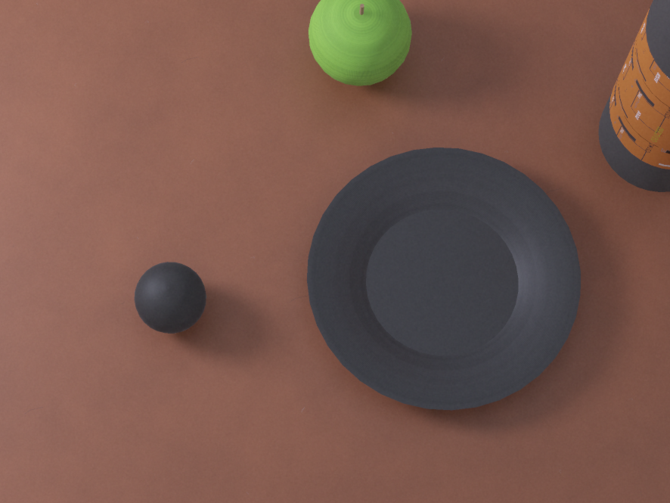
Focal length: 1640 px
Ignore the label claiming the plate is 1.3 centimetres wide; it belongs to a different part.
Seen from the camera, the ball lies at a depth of 95.6 centimetres.
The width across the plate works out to 16.4 centimetres.
